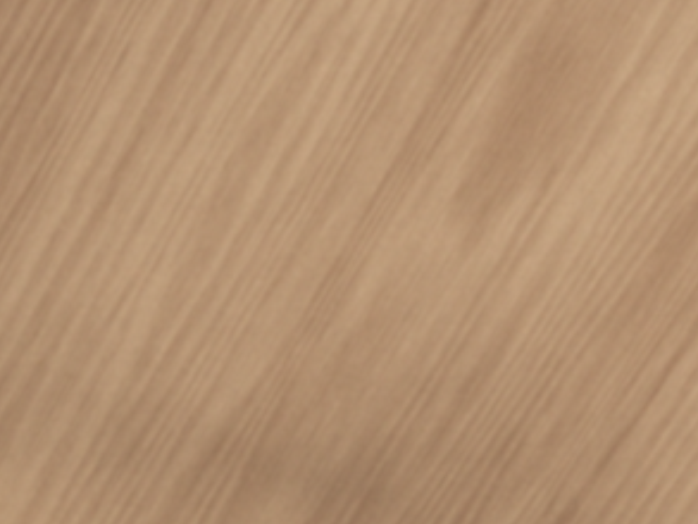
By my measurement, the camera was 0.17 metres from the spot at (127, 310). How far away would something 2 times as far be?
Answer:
Going by the figure you gave, it's 0.34 metres.
